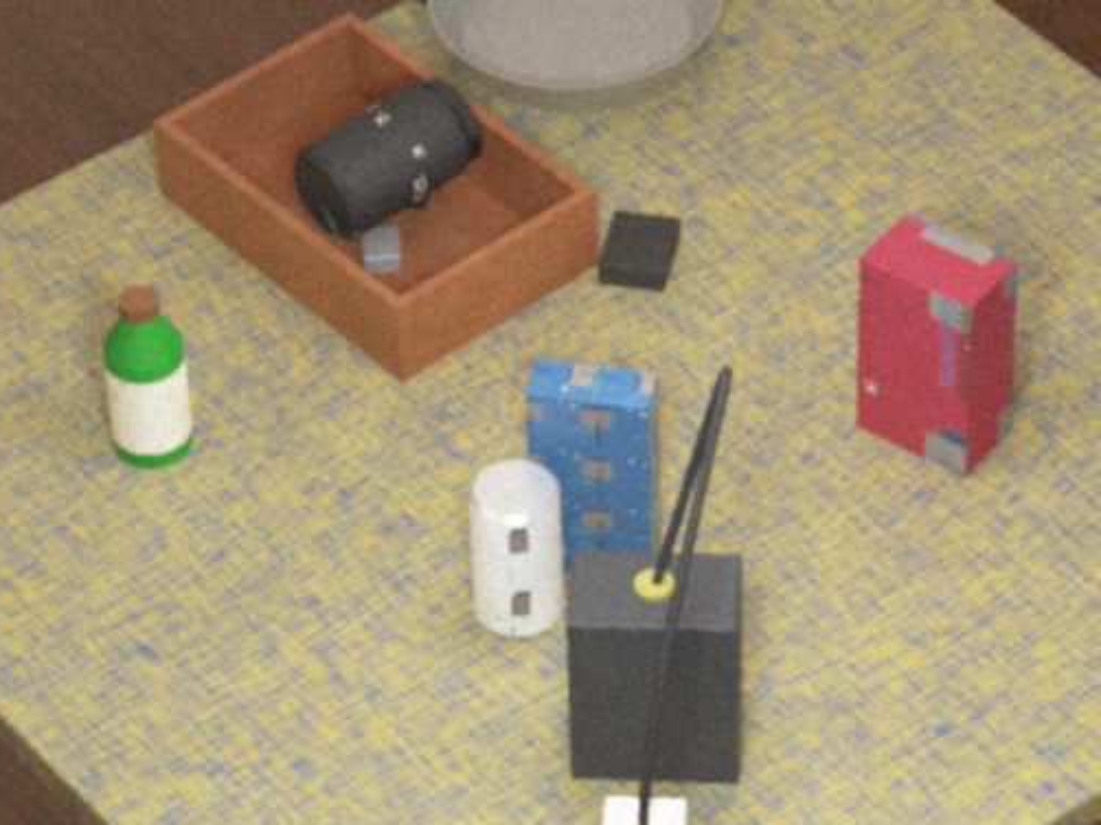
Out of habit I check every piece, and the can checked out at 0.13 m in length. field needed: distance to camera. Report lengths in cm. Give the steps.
True span = 13.0 cm (given)
Endpoints: (513, 461), (519, 634)
Span in pixels = √((519 − 513)² + (634 − 461)²) = 173 px
Focal length ≈ 5480 px
Depth = focal length × true span ÷ span in pixels = 5480 × 13.0 ÷ 173 = 411.8 cm
